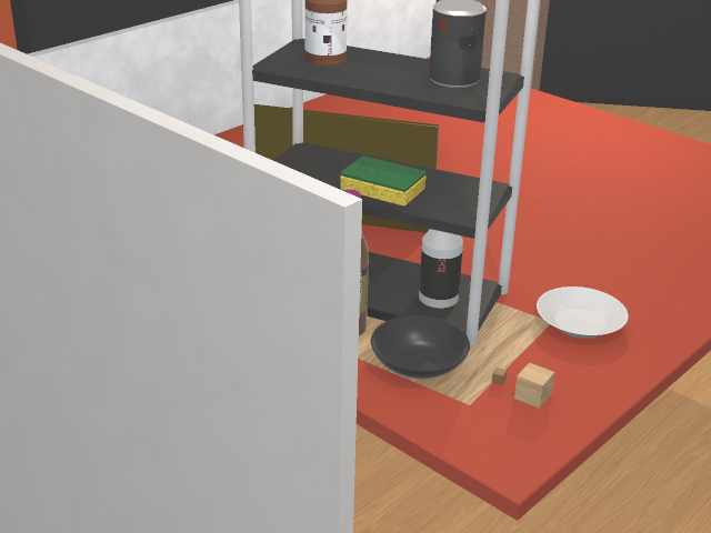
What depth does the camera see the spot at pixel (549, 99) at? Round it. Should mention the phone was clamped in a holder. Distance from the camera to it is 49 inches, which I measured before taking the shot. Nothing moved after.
49 inches
